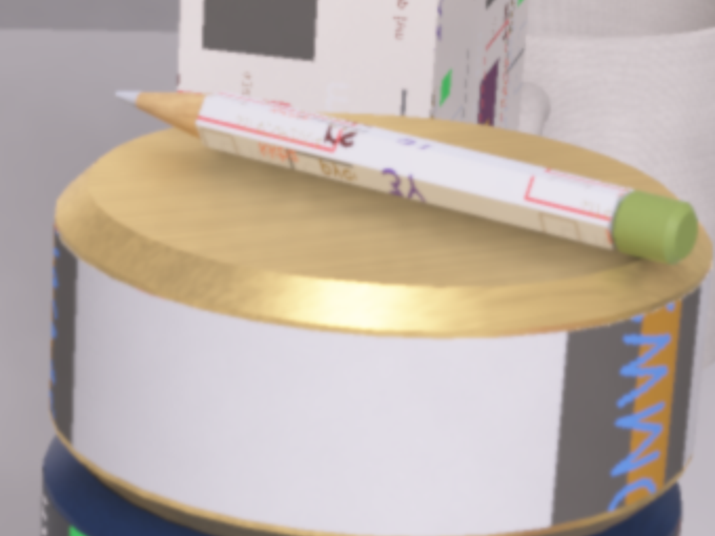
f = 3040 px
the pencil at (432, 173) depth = 38.4 centimeters
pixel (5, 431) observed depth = 59.2 centimeters
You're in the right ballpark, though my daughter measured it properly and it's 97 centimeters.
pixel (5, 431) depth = 97 centimeters
